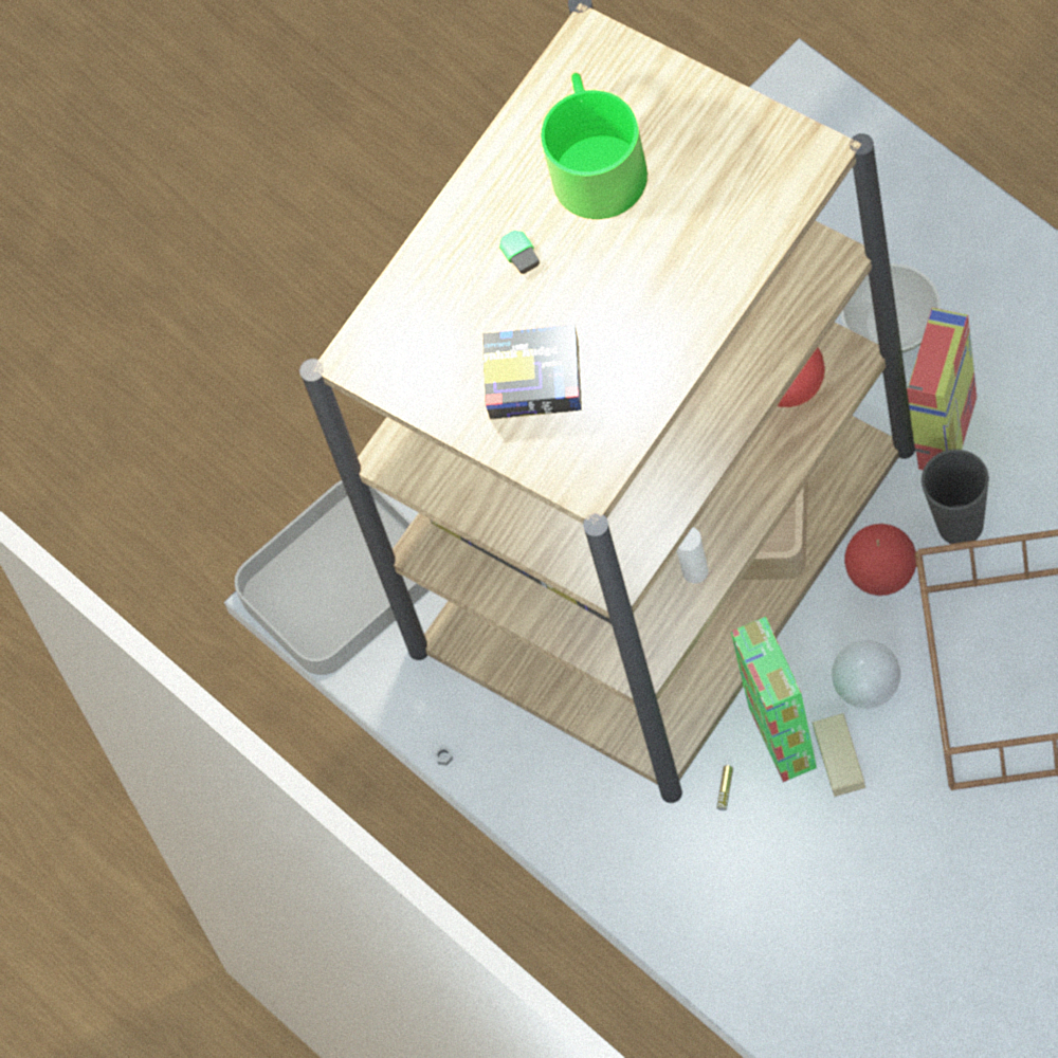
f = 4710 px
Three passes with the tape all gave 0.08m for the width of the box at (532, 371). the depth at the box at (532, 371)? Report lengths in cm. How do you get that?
Physical size ≈ 8.0 cm (from the question)
Edge pixels: (484, 376), (580, 367)
Size in the image = √((580 - 484)² + (376 - 367)²) = 96 px
Distance = focal length · physical size / size in the image = 4710 · 8.0 / 96 = 392.5 cm
